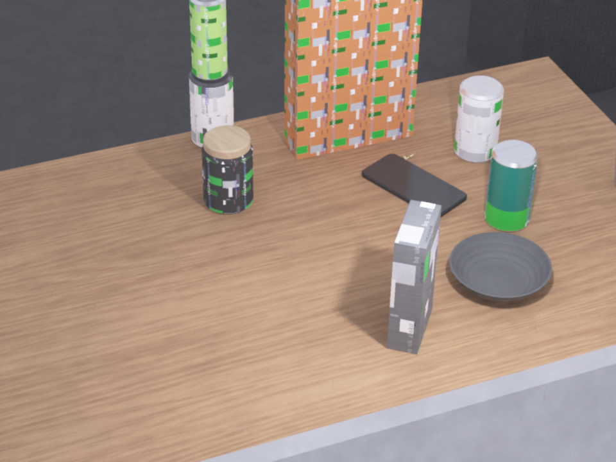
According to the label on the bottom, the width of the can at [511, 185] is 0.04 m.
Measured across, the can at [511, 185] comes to 0.04 m.
